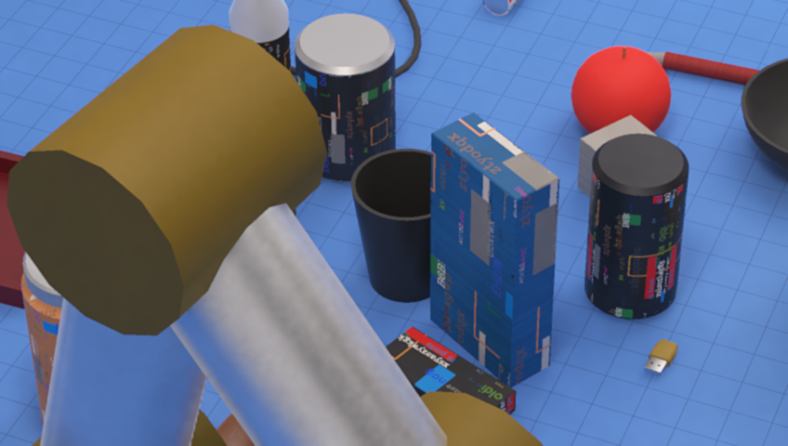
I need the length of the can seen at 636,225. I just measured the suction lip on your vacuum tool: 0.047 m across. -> 0.13 m.
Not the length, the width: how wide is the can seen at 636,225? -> 0.06 m.
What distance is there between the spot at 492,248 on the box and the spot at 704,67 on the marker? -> 0.39 m.
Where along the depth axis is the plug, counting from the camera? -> 1.59 m.
